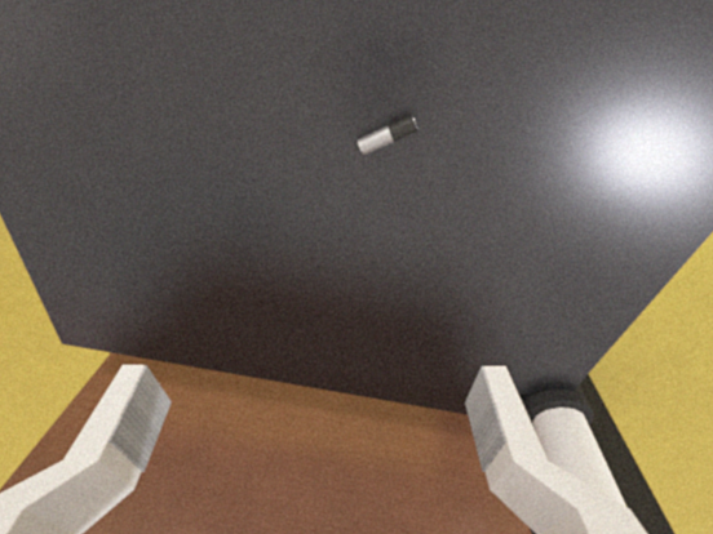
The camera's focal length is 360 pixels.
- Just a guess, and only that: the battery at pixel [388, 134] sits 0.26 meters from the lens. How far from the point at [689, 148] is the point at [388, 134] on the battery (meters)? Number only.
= 0.249
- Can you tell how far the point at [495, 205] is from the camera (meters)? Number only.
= 0.34
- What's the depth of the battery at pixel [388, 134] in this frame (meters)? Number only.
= 0.295
